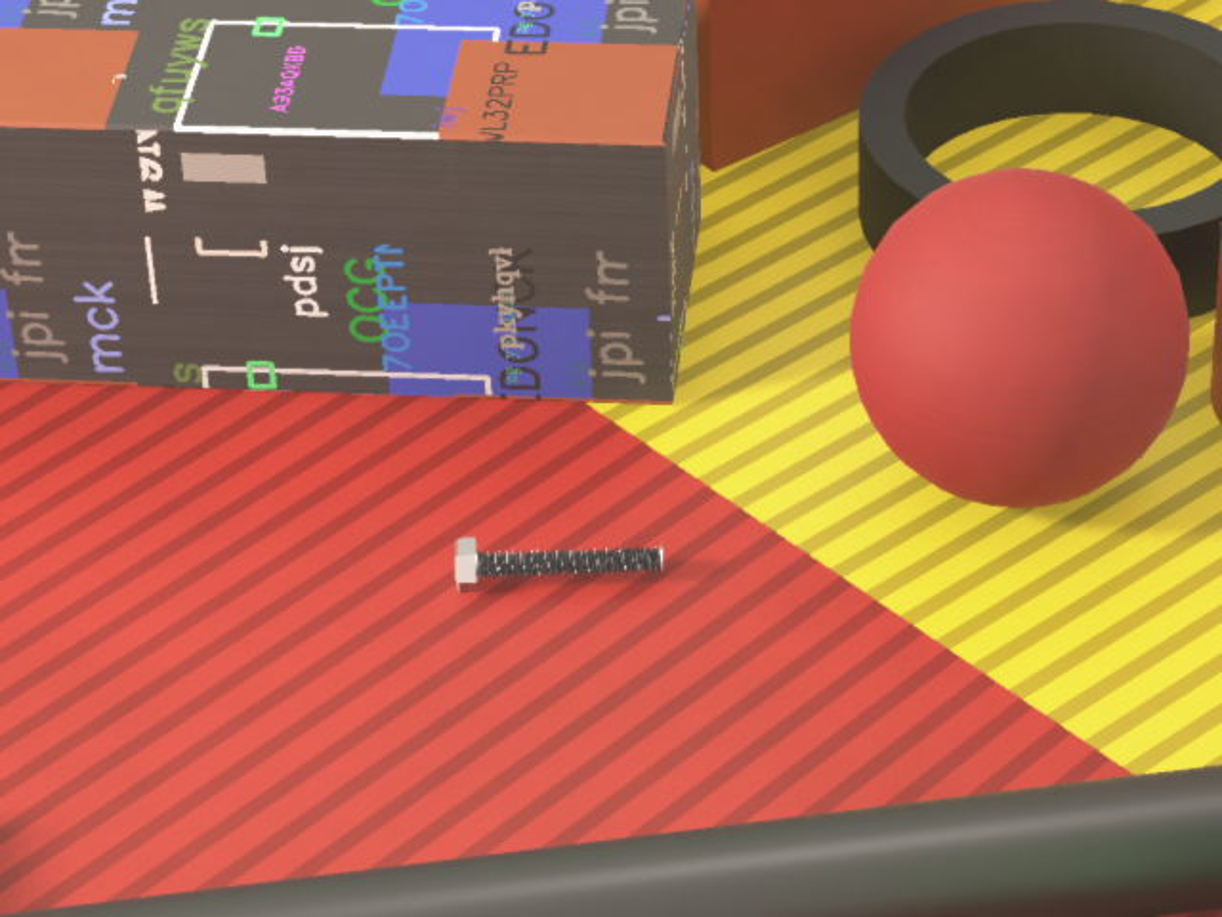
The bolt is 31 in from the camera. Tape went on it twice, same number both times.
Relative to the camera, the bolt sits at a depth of 31 in.
